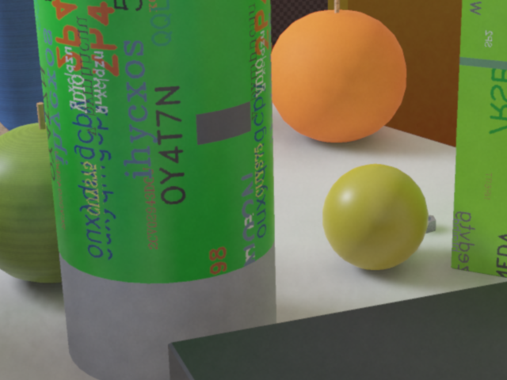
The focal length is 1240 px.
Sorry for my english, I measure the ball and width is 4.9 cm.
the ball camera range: 56.3 cm.
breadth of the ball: 4.9 cm.
